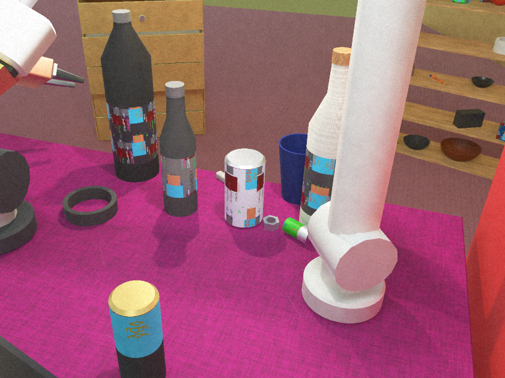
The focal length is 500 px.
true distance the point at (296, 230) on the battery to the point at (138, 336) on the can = 36.5cm.
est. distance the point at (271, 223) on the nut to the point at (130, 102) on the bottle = 32.7cm.
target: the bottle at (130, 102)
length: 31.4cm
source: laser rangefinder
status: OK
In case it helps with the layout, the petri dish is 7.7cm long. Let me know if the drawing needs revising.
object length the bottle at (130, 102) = 31.4cm.
